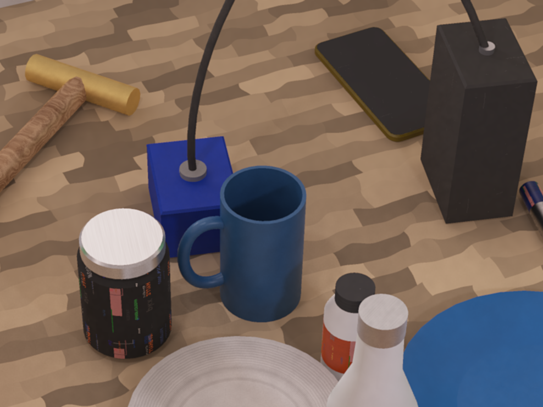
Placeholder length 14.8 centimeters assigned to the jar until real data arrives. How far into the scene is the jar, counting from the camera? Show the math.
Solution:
True size ≈ 11.9 cm
Edges: (121, 208), (126, 358)
Apparent size = √((126 - 121)² + (358 - 208)²) = 150 px
Focal length ≈ 1530 px
Distance from the camera = focal length × true size / apparent size = 1530 × 11.9 / 150 = 121.4 cm
